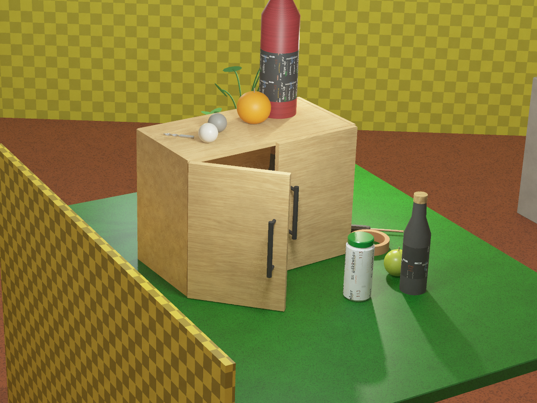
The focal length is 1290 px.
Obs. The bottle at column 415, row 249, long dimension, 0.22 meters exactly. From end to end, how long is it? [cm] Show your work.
Real size = 22.0 cm (as stated)
There's nothing to calculate: the length is 22.0 cm.
